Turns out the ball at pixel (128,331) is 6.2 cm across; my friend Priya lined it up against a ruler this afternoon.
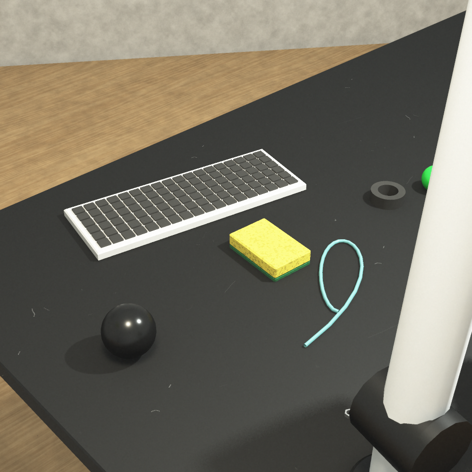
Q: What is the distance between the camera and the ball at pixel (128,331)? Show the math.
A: Real size = 6.2 cm, as given
Opposite edges: (108, 351), (148, 311)
Size in the image = √((148 - 108)² + (351 - 311)²) = 57 px
Focal length ≈ 800 px
Distance from the camera = focal length · real size / size in the image = 800 · 6.2 / 57 = 87.0 cm
